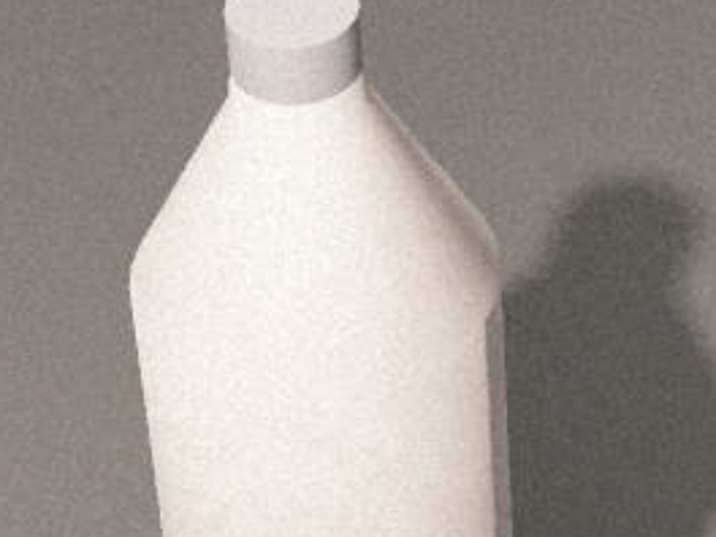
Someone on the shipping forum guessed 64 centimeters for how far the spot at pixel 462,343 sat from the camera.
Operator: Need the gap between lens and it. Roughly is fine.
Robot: 82 centimeters
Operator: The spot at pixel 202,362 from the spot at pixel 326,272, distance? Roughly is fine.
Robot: 4 centimeters
